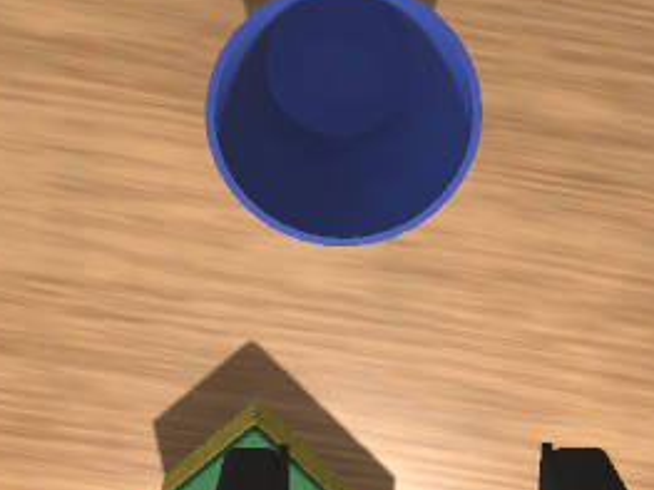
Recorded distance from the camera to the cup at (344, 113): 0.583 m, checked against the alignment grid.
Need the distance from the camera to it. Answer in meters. 0.583
